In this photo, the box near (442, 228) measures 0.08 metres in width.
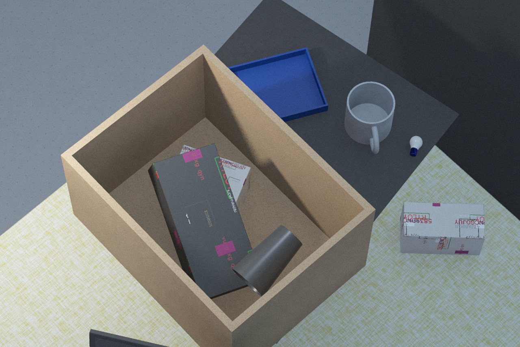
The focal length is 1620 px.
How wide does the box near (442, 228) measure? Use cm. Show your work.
Real size ≈ 8.0 cm (given)
Answer: 8.0 cm
